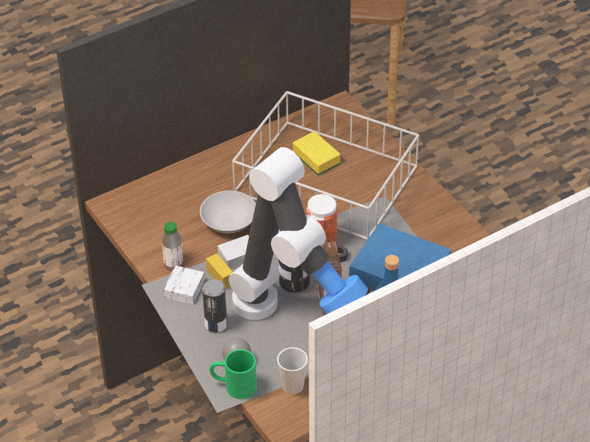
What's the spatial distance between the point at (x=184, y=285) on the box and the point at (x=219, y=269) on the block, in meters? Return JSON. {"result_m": 0.09}
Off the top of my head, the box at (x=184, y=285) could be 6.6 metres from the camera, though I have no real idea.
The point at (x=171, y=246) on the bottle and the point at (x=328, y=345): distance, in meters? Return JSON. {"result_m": 0.86}
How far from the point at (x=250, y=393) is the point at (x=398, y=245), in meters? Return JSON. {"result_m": 0.55}
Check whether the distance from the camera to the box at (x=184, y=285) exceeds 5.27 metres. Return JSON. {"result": false}
